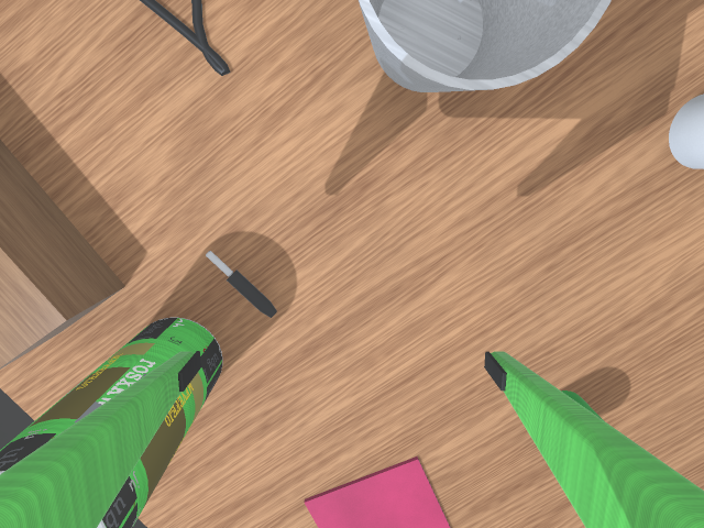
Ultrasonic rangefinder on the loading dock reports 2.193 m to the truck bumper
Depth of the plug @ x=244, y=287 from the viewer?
about 0.238 m
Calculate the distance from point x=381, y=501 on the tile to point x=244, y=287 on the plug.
about 0.172 m
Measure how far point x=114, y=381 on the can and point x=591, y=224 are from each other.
about 0.256 m
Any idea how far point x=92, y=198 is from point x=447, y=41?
about 0.208 m
